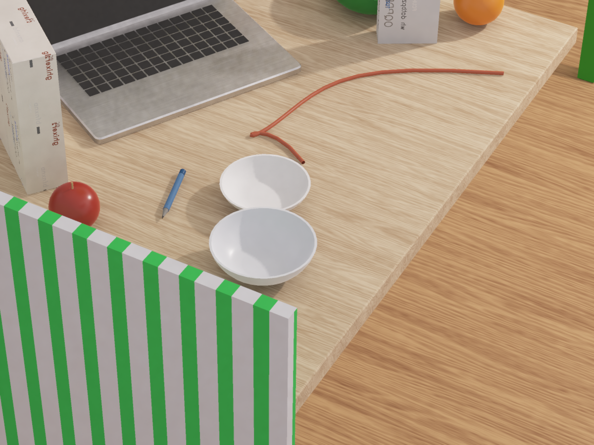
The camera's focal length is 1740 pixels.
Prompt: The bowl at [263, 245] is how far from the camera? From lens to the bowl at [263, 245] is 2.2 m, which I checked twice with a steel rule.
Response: 2.2 m

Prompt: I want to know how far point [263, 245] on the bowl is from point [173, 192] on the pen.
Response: ~0.15 m

